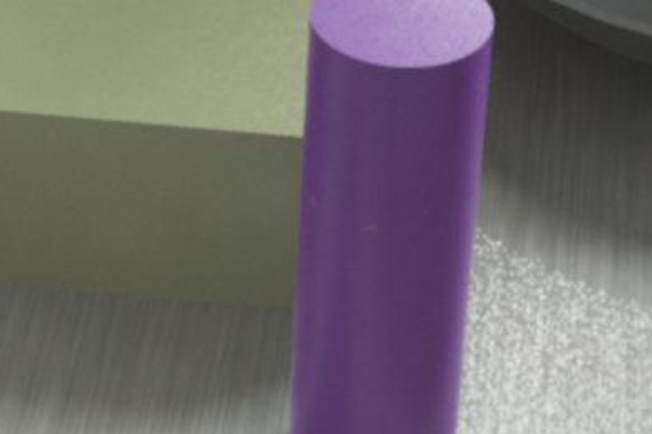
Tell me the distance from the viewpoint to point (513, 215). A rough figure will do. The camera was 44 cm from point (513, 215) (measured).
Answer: Based on your figure, 44 cm.
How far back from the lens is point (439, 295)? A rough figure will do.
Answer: The depth is 37 cm.
